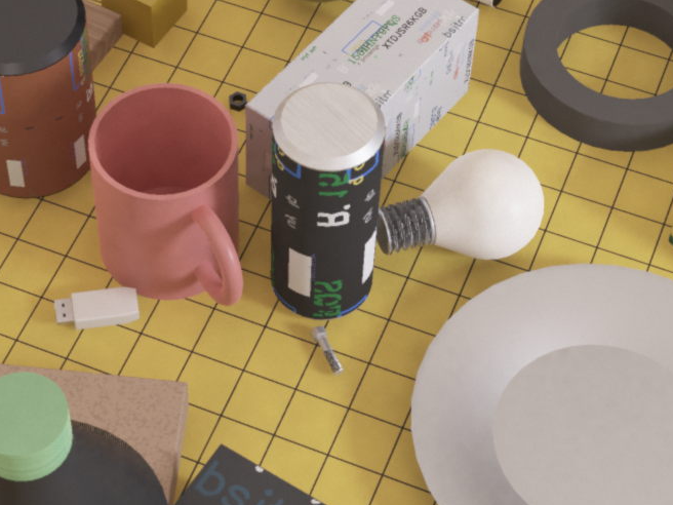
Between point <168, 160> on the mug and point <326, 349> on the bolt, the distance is 13.5 centimetres.
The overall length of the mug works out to 11.2 centimetres.
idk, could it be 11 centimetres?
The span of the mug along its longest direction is 11.2 centimetres.
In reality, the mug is 7.2 centimetres wide.
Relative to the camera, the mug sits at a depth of 101.3 centimetres.
